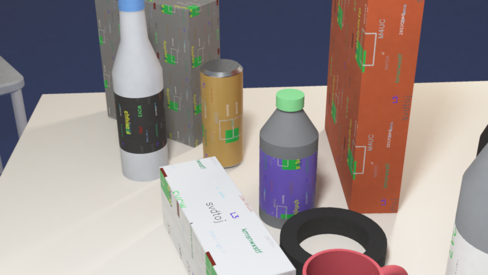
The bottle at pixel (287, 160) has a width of 6.2 cm.
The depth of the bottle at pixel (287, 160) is 68.5 cm.
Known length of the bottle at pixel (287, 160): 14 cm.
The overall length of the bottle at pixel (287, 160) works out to 14 cm.
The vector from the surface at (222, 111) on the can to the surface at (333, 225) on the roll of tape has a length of 19.4 cm.
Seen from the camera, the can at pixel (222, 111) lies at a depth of 78 cm.
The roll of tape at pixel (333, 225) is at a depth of 69.4 cm.
